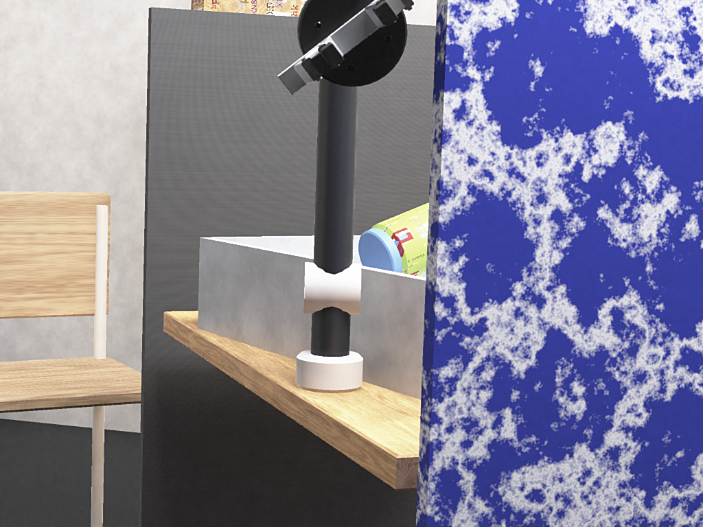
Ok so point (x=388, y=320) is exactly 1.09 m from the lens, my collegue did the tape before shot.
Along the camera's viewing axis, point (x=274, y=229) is 1.61 m out.
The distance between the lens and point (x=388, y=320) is 1.09 m.
